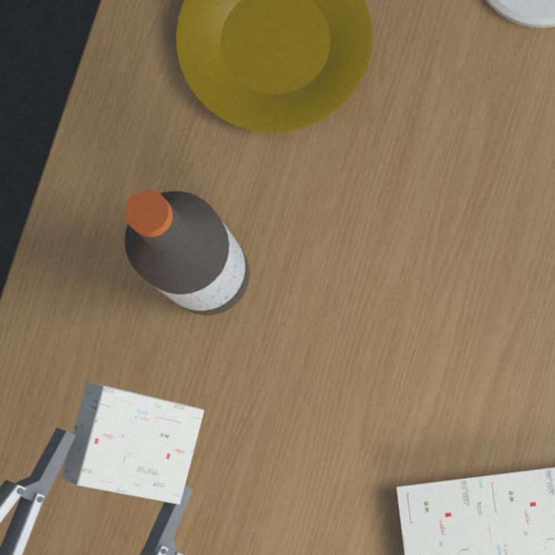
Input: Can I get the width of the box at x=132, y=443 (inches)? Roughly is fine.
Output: 3 in
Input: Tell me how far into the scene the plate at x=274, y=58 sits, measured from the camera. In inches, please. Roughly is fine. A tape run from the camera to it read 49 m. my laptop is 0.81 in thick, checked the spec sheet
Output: It looks closer to 49 in, so I'd double-check that 49 m.
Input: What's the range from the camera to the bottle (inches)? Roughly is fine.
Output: 39 in
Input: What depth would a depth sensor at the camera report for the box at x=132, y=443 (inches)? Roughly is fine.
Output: 37 in
